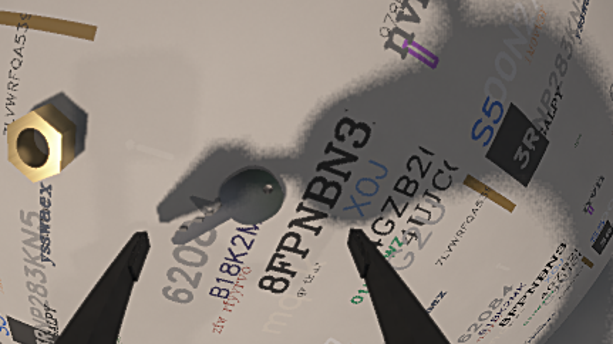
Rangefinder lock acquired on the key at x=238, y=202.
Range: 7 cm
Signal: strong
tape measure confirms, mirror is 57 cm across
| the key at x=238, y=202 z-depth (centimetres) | 7 |
